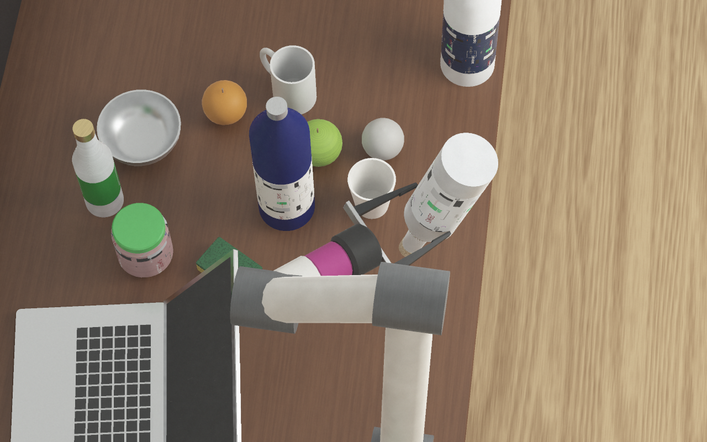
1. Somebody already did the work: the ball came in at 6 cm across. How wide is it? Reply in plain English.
The span of the ball from edge to edge is 6 cm.
